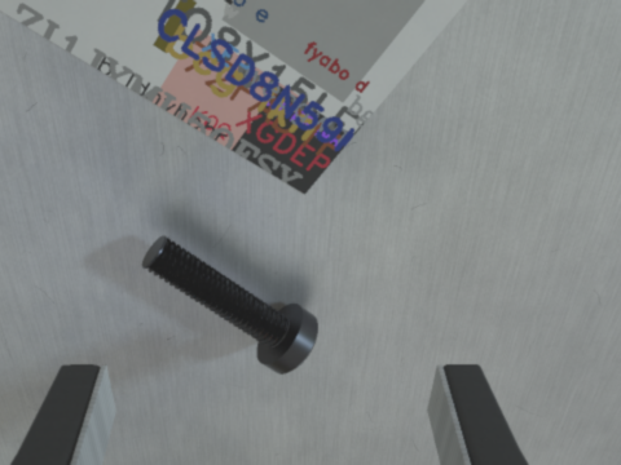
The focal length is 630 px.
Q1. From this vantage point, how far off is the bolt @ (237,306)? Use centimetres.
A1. 16.3

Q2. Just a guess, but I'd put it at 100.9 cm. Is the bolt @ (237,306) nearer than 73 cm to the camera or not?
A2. Yes

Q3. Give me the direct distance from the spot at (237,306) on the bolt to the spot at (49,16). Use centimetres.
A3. 8

